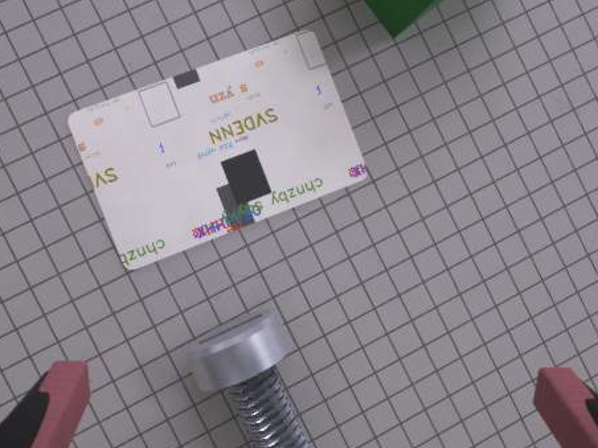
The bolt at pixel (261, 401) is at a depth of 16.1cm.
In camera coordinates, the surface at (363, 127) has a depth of 18.5cm.
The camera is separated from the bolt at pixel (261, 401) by 16.1cm.
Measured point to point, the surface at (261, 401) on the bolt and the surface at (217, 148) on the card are 7.1cm apart.
